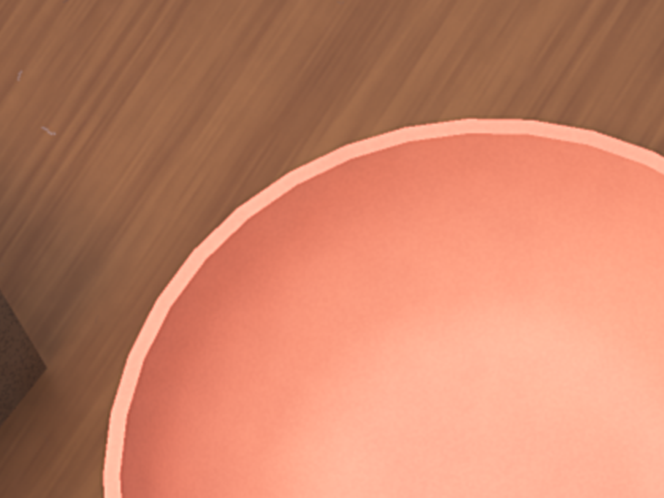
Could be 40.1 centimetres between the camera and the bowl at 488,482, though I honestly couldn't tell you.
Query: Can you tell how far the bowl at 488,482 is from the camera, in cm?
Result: 43.5
